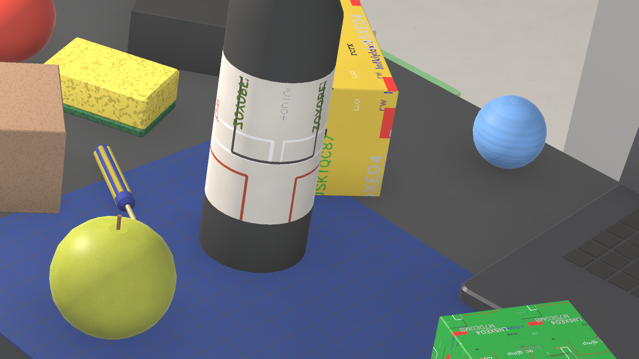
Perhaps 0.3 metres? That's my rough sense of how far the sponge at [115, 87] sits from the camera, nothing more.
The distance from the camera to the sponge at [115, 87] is 1.5 metres.
